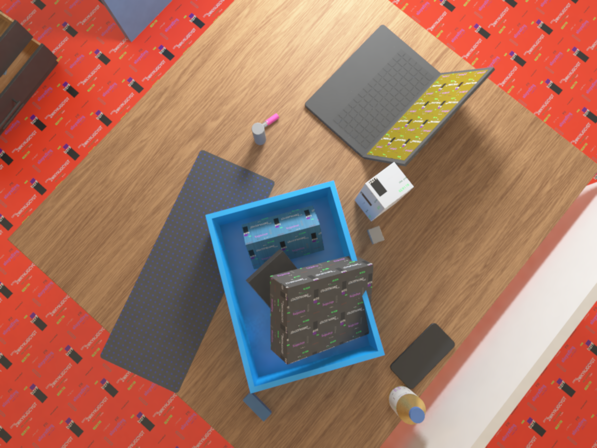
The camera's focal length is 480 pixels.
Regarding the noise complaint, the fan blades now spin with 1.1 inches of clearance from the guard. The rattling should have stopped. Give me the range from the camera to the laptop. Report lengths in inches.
48.9 inches
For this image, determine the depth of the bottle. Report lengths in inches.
40.2 inches
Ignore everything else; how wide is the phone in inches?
3 inches
